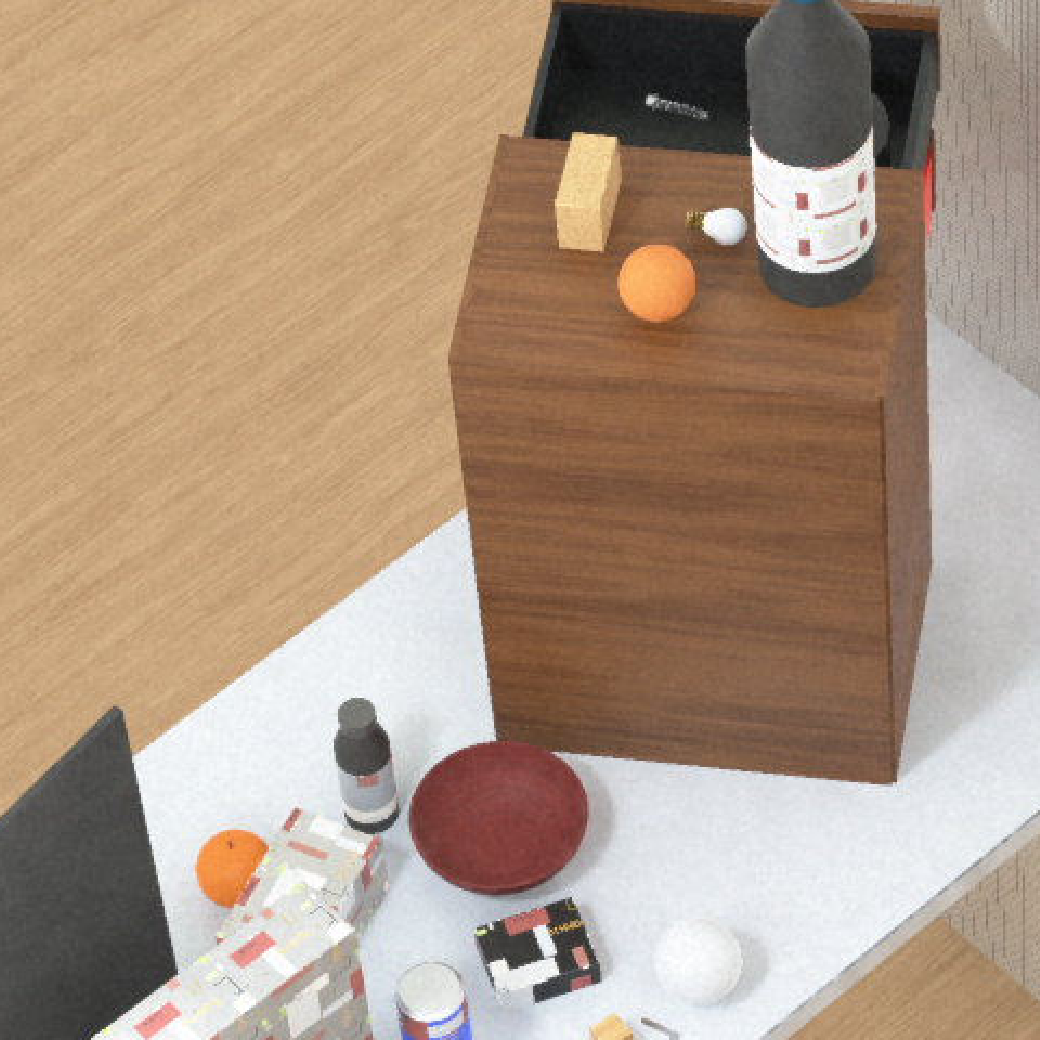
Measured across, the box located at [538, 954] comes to 0.08 meters.
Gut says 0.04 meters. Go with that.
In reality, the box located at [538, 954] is 0.08 meters wide.
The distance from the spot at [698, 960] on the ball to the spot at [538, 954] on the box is 0.13 meters.
